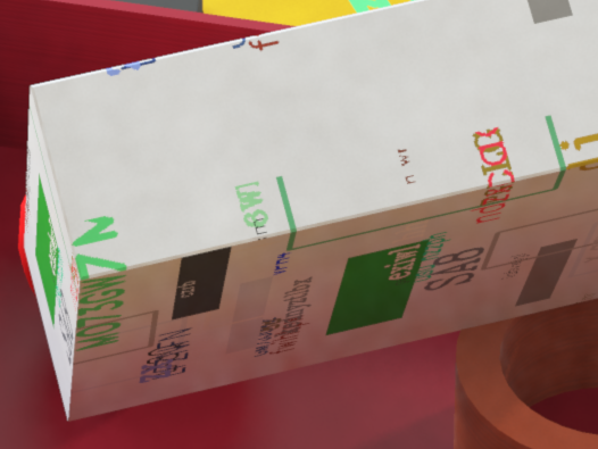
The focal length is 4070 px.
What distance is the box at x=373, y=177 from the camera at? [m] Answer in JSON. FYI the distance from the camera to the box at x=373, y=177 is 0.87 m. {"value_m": 0.87}
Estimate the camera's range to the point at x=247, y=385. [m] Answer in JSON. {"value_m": 1.02}
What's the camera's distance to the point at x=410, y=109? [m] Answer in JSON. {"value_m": 0.88}
